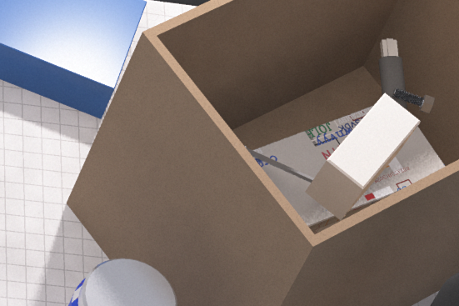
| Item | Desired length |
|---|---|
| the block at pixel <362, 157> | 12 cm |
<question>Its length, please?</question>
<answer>9 cm.</answer>
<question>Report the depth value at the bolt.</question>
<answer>271 cm.</answer>
